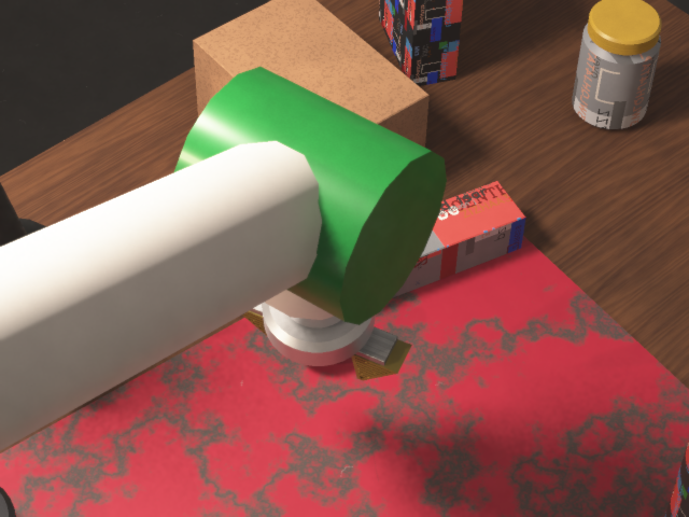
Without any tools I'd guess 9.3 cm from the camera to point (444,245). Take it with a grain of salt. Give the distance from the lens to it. 119 cm
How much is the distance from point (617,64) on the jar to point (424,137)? 15.9 cm
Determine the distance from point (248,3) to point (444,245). 153.4 cm
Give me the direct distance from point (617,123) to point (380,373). 39.4 cm
